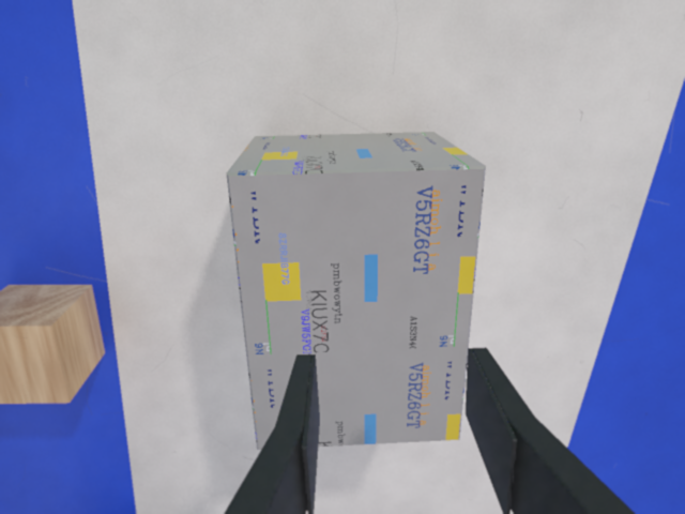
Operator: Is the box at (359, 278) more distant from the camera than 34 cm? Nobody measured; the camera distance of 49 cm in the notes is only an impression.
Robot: no
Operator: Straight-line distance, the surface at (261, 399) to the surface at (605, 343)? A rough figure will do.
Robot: 20 cm
